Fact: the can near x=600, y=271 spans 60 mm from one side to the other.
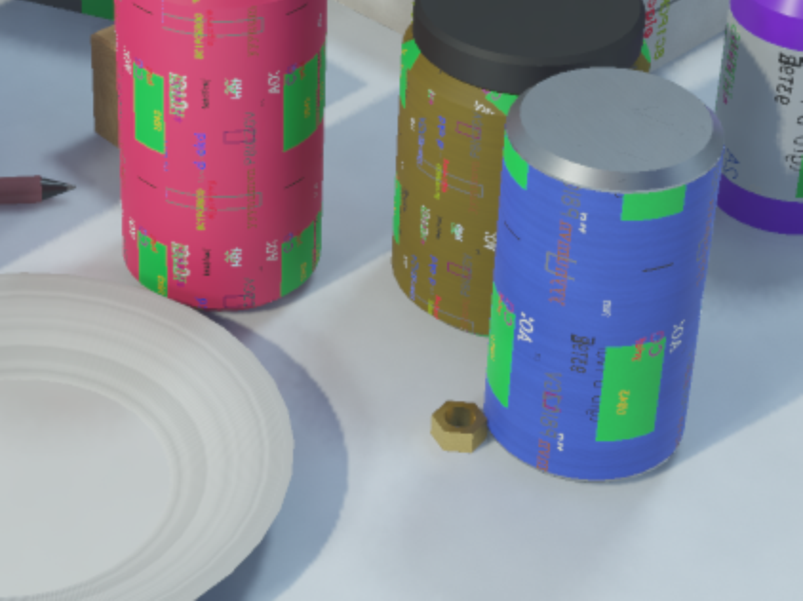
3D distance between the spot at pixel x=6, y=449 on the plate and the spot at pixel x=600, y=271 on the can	192 mm.
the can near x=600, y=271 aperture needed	60 mm.
